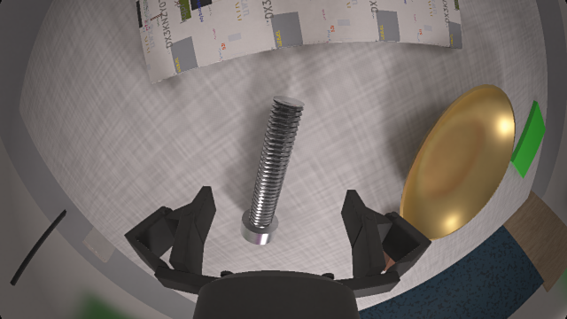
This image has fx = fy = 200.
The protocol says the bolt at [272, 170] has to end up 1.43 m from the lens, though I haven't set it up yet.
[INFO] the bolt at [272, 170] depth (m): 0.13
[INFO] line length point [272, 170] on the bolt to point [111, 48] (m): 0.17
